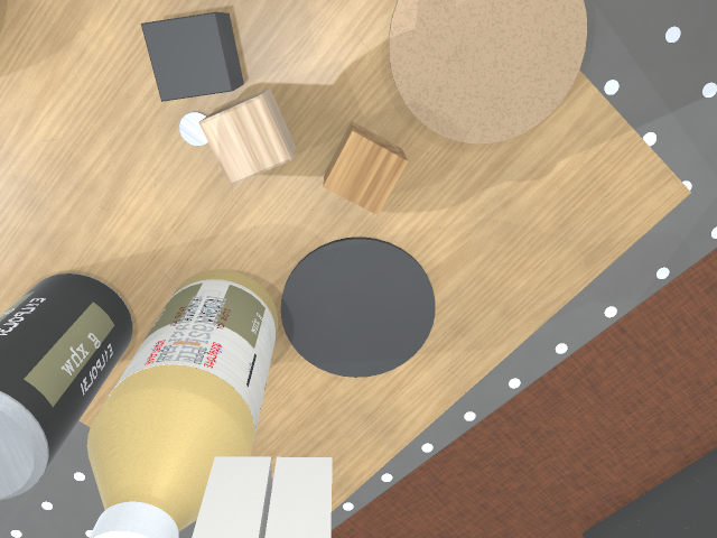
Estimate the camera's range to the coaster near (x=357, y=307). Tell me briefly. The camera sees the coaster near (x=357, y=307) at a depth of 36 centimeters.
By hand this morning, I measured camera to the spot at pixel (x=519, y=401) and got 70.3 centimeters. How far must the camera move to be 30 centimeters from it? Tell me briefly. It works out to 40.3 centimeters.
